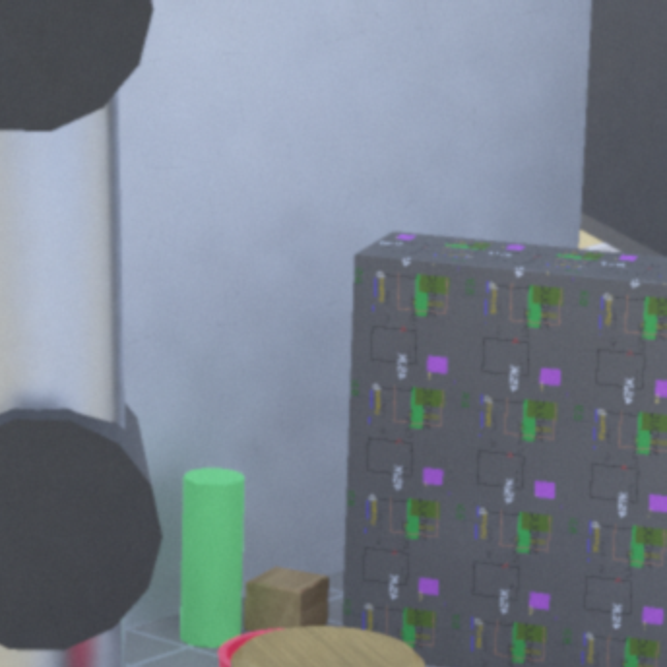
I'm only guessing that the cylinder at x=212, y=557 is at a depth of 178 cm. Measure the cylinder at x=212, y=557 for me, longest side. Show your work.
Distance ≈ 173.4 cm
Endpoints: (210, 646), (214, 470)
Size in pixels = √((214 - 210)² + (646 - 470)²) = 176 px
Focal length ≈ 3630 px
True size = distance · size in pixels / focal length = 173.4 · 176 / 3630 = 8.4 cm
